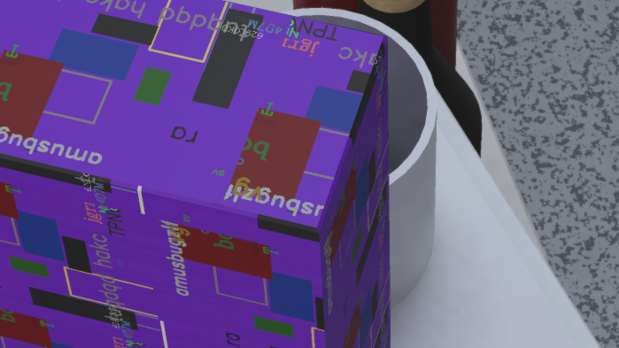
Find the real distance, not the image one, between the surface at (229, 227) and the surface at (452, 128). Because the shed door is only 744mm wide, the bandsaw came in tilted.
300mm
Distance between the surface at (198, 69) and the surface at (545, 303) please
251mm
